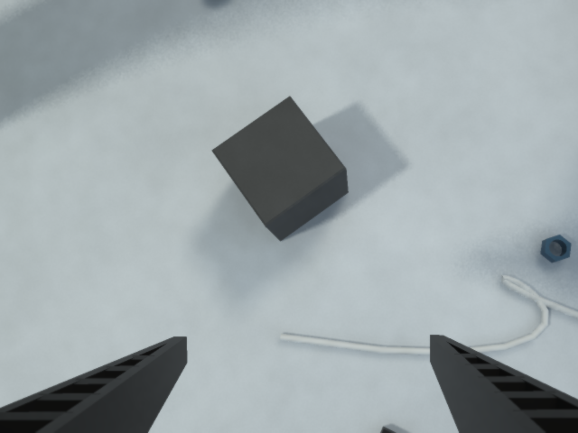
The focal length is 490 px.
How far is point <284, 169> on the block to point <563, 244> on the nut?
15.4 cm
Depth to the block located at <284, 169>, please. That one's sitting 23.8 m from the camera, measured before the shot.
23.8 m can't be right. It looks like about 23.8 cm.
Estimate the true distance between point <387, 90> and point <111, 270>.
19.1 cm
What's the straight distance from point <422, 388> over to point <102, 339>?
17.6 cm
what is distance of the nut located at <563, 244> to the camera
25.4 cm
